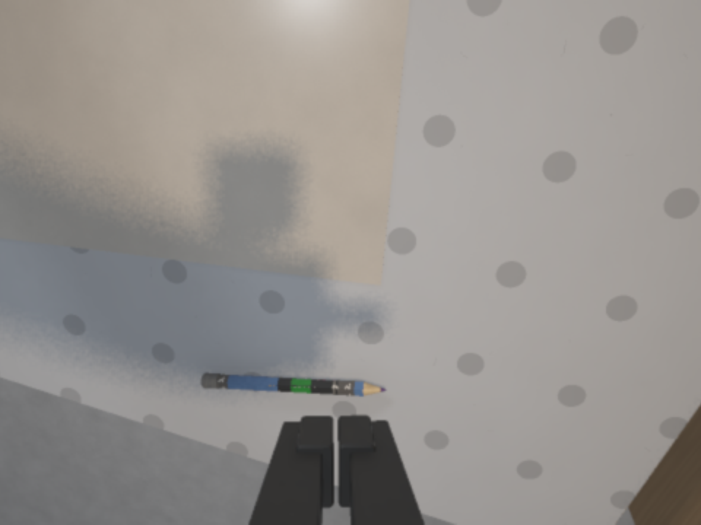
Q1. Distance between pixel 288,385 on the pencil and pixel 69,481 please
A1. 65.9 inches

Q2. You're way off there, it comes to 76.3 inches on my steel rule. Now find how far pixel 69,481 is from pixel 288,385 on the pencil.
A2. 76.3 inches

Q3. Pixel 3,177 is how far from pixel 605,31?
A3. 13.7 inches

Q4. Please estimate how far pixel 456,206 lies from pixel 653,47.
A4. 4.6 inches

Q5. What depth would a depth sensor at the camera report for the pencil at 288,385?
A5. 13.8 inches

